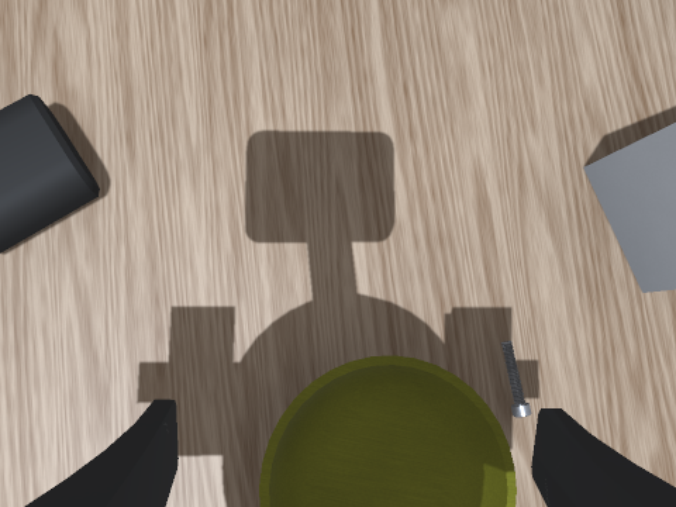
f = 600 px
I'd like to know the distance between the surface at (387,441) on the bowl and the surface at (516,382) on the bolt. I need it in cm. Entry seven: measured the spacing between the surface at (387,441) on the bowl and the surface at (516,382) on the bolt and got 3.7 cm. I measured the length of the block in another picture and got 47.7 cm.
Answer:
3.7 centimeters
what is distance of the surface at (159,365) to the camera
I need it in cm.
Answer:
14.8 centimeters
